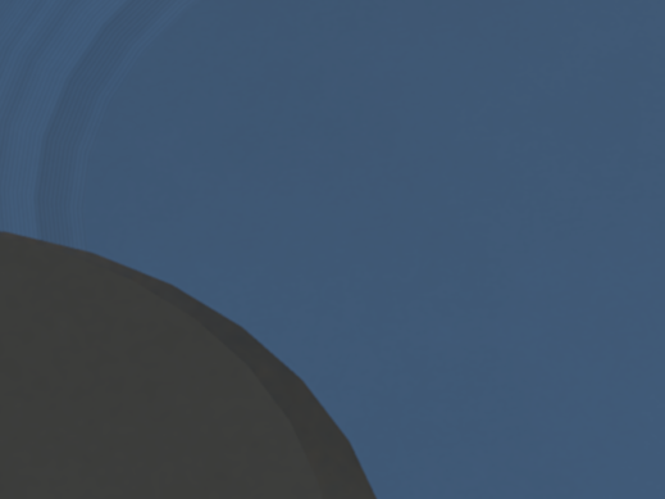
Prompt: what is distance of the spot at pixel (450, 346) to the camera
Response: 15.7 inches

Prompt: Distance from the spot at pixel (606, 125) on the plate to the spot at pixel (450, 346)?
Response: 1.4 inches

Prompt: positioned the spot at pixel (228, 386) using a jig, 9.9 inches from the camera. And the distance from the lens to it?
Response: 9.9 inches

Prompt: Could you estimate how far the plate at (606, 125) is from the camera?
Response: 16.5 inches

